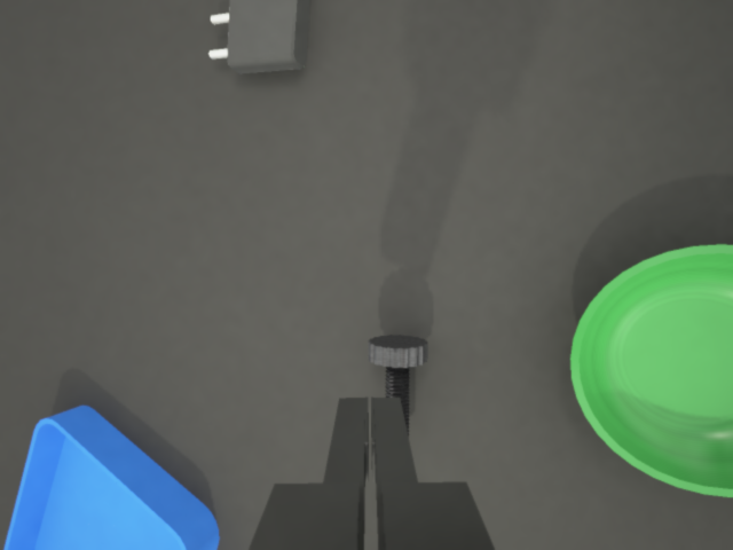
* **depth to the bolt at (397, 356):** 18 cm.
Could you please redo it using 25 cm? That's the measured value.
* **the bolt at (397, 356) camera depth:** 25 cm.
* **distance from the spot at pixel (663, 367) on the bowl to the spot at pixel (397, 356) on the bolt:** 15 cm.
